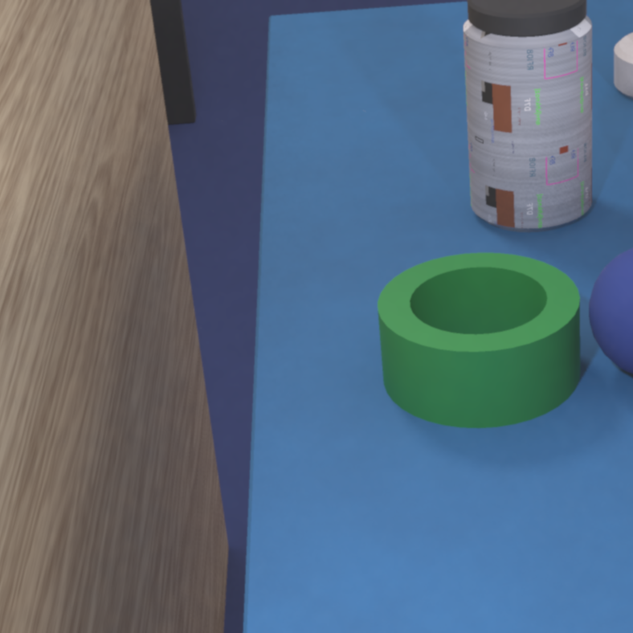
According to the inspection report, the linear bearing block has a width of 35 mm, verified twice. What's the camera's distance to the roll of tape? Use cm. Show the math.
True size ≈ 10.8 cm
Opposite edges: (380, 341), (579, 339)
Apparent size = √((579 − 380)² + (341 − 339)²) = 199 px
Focal length ≈ 1590 px
Depth = focal length × true size ÷ apparent size = 1590 × 10.8 ÷ 199 = 86.3 cm
